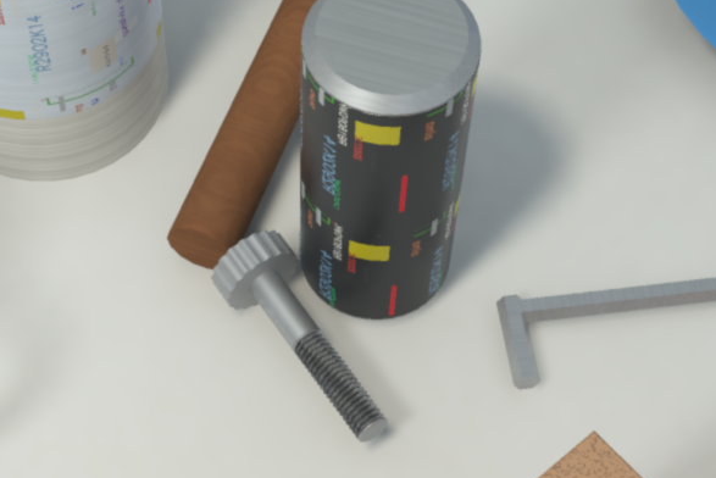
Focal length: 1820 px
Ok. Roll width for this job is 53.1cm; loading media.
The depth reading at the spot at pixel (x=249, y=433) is 61.2cm.
